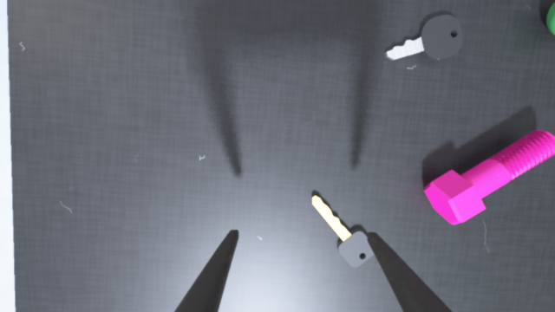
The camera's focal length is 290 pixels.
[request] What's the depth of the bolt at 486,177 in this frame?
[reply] 157 mm
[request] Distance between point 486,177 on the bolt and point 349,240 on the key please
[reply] 81 mm
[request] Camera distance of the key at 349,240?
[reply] 172 mm
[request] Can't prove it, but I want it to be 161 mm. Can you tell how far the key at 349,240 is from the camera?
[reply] 172 mm
